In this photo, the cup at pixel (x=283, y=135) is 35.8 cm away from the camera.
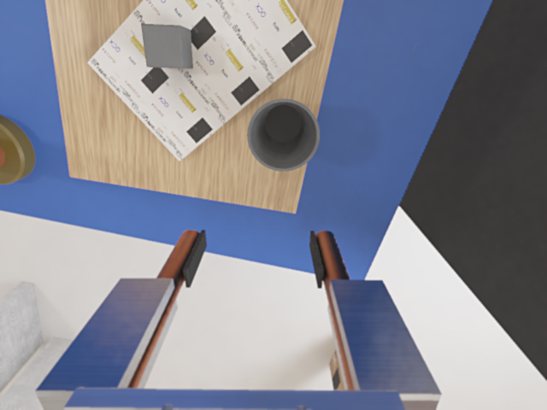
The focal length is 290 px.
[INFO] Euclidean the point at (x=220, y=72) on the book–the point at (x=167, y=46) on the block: 6.1 cm
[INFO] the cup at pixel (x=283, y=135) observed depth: 35.8 cm
